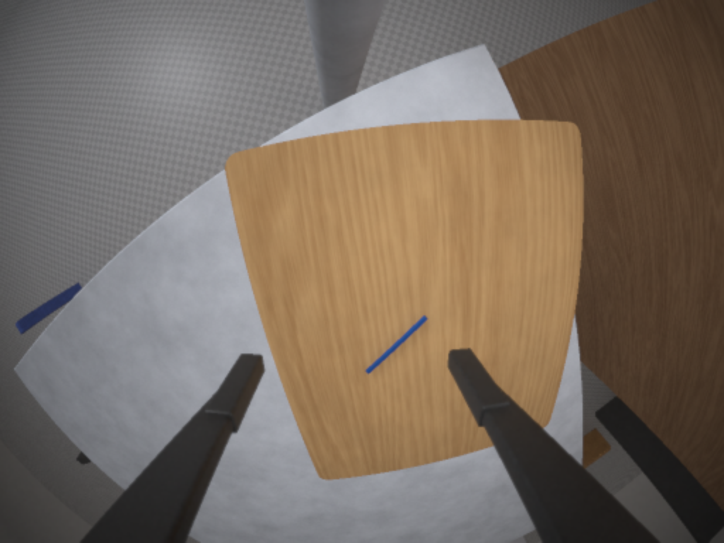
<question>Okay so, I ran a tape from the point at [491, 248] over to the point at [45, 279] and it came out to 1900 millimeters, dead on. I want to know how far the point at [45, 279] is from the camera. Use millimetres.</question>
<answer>~1047 mm</answer>
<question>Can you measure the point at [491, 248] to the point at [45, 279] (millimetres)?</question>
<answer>1900 mm</answer>
